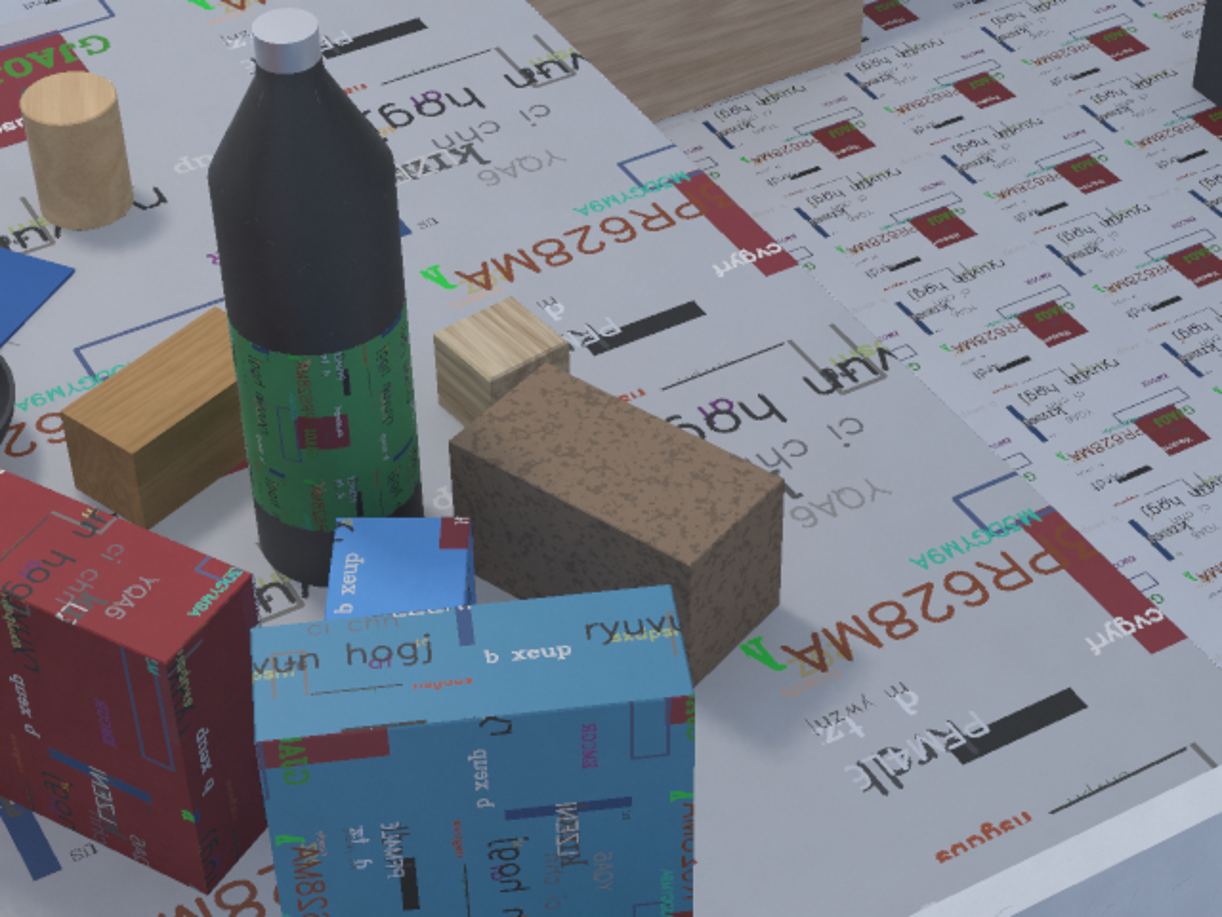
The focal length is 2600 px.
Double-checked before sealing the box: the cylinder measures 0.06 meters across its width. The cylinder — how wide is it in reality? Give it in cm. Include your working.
Physical size = 6.0 cm (given)
There's nothing to calculate: the width is 6.0 cm.
